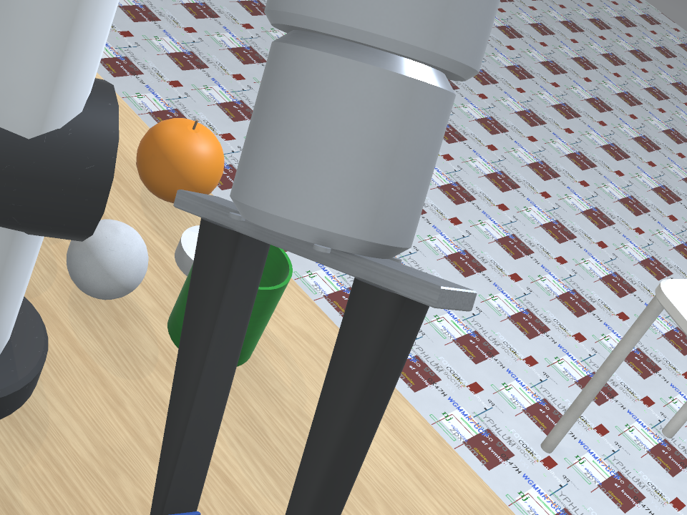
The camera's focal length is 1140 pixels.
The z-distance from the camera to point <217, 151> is 107.3 centimetres.
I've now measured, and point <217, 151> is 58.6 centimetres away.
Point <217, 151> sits 58.6 centimetres from the camera.
